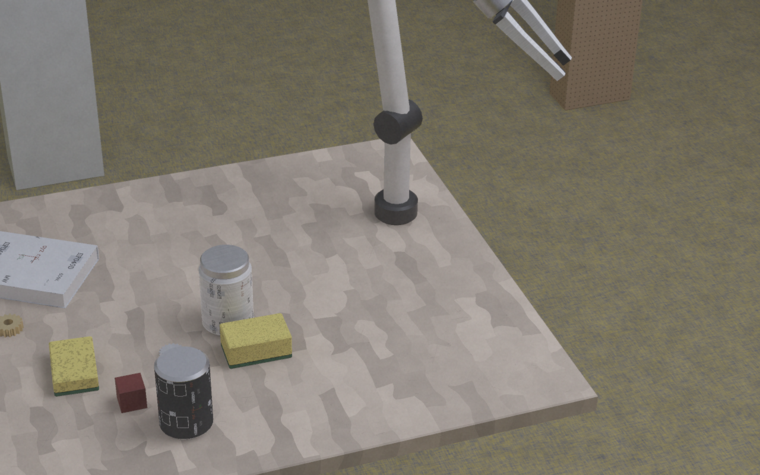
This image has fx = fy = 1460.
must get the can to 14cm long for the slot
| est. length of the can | 13cm |
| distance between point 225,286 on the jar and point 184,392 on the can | 23cm |
